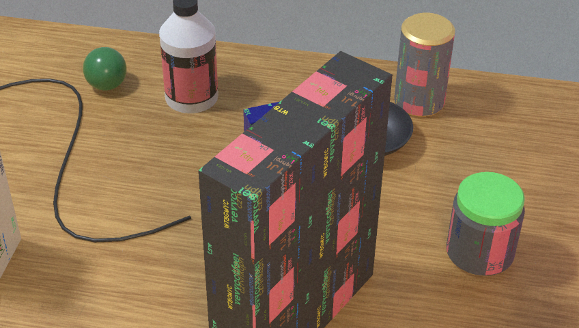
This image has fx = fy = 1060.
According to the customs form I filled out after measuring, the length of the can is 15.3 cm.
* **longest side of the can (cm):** 15.3
